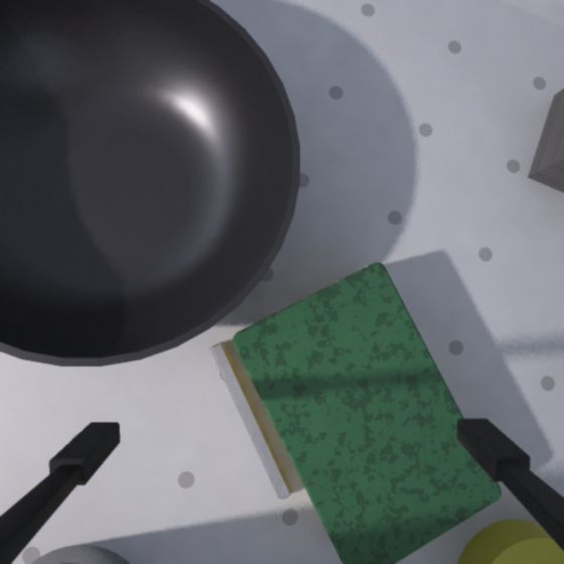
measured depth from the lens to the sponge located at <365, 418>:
0.176m
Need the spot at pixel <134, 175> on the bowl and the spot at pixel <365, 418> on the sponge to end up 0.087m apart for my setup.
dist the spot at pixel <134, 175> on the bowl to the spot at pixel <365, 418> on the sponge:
0.15m
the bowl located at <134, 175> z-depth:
0.204m
